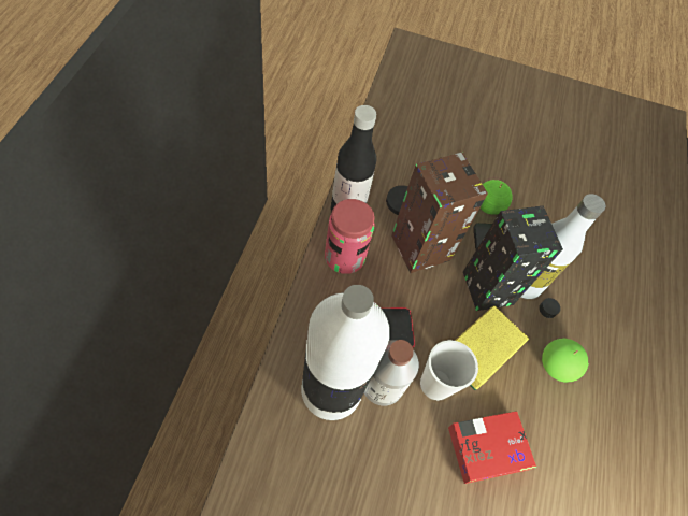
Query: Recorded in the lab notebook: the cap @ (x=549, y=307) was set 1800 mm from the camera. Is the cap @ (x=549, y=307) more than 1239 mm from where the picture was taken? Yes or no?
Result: yes
